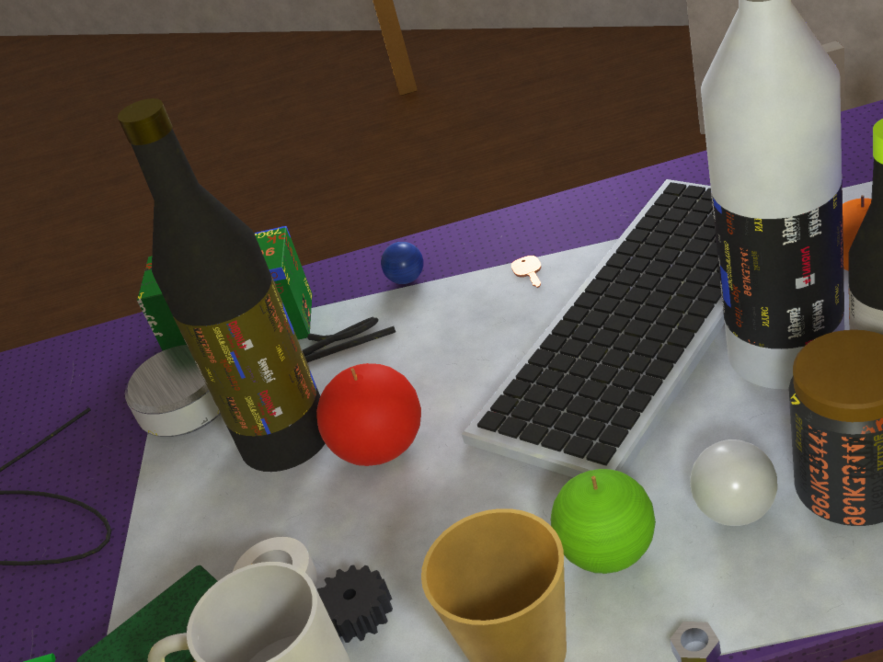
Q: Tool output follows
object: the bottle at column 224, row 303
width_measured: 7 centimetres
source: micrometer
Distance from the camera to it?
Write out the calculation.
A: Actual span = 7.0 cm (given)
Endpoints: (168, 306), (265, 261)
Apparent span = √((265 - 168)² + (306 - 261)²) = 107 px
Focal length ≈ 1160 px
Depth = focal length · actual span / apparent span = 1160 · 7.0 / 107 = 75.9 cm
